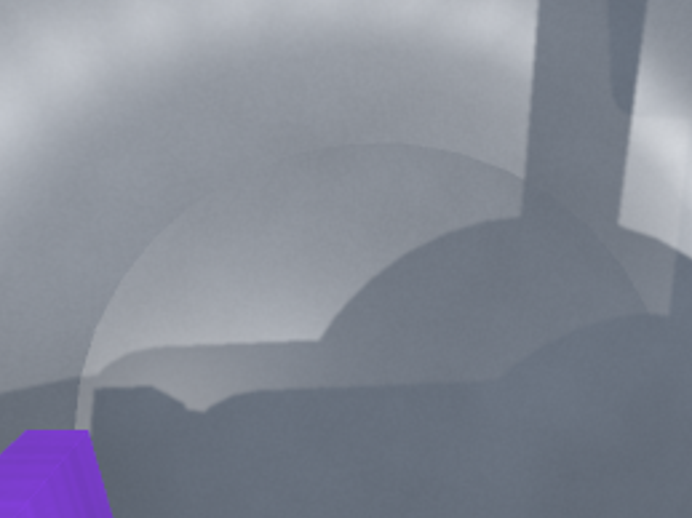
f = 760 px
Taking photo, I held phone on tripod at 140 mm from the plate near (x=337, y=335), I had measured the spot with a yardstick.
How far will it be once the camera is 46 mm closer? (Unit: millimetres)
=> 94 mm
